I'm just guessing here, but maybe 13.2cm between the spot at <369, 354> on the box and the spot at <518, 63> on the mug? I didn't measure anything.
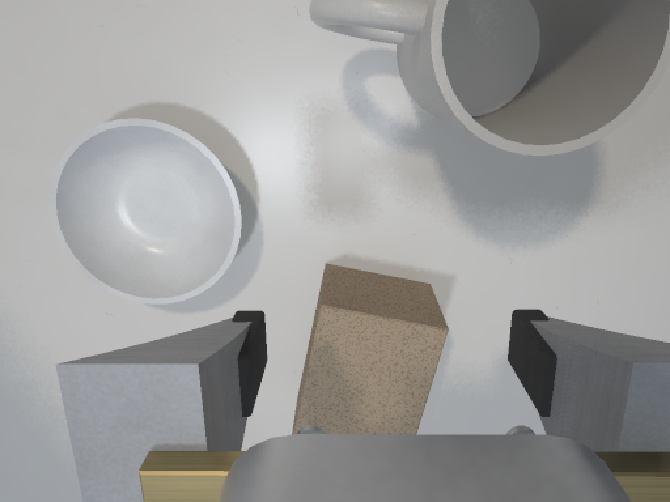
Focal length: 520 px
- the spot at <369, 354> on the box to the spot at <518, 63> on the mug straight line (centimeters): 14.7
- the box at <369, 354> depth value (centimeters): 23.1
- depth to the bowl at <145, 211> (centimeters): 26.2
